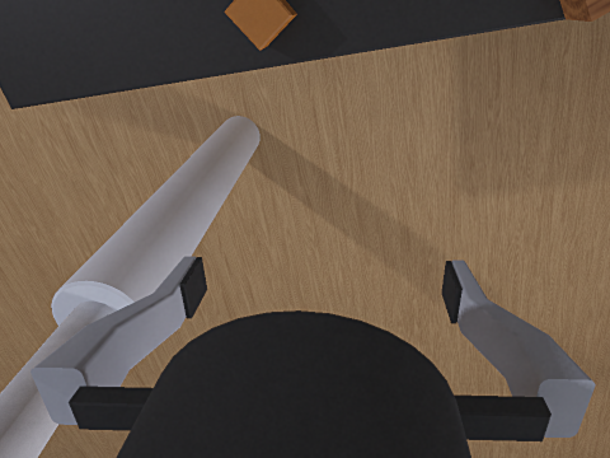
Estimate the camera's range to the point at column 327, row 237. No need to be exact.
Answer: About 110 cm.
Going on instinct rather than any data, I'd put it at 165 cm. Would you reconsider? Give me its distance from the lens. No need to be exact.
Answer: About 110 cm.
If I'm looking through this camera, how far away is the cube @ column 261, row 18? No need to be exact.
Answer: About 28 cm.
